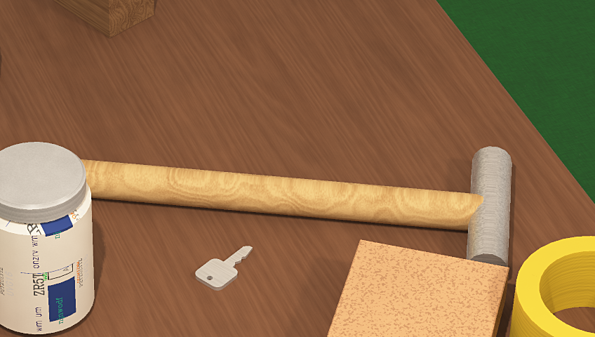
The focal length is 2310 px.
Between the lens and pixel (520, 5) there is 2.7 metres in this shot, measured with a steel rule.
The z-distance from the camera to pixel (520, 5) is 2.7 metres.
